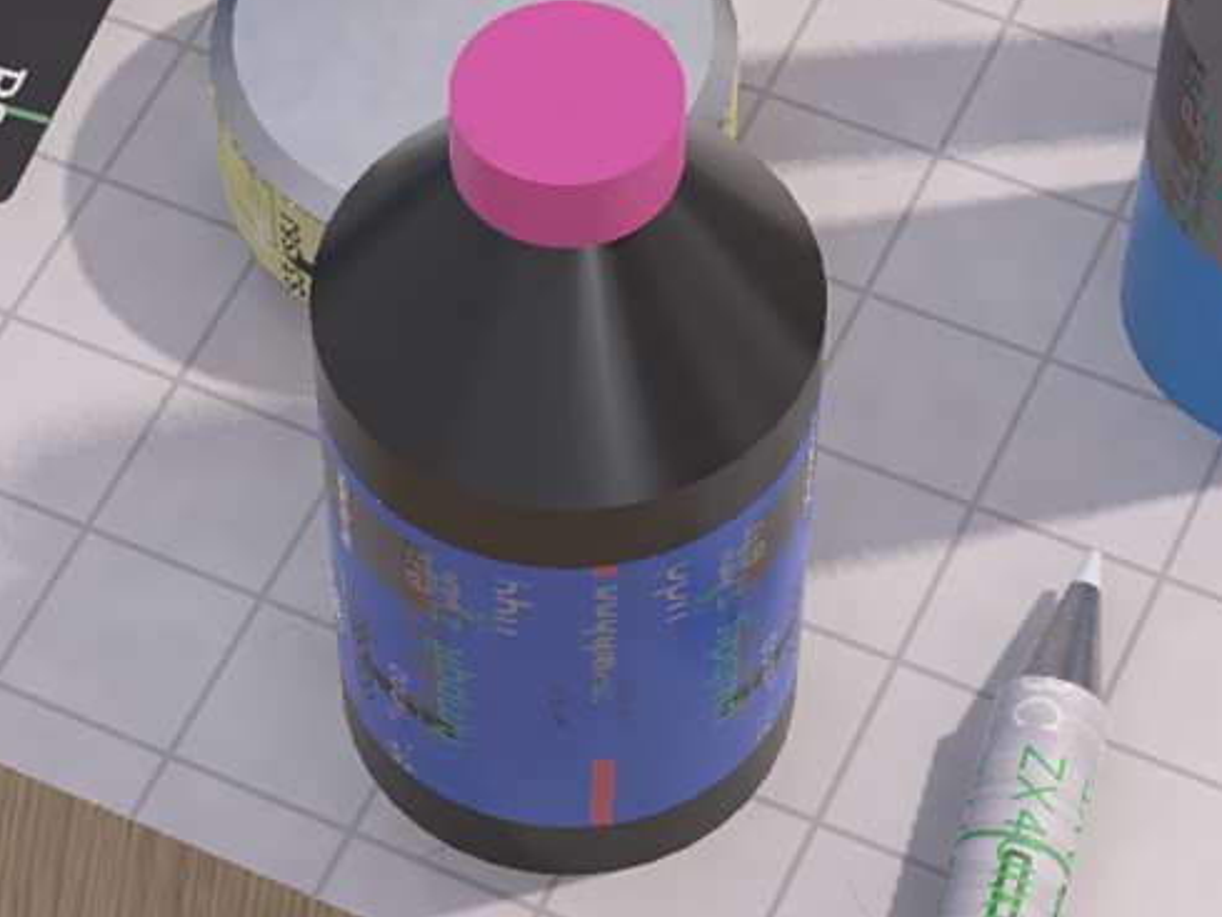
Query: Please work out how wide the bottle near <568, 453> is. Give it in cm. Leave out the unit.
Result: 6.7
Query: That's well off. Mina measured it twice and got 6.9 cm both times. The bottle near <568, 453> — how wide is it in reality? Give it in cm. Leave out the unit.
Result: 6.9
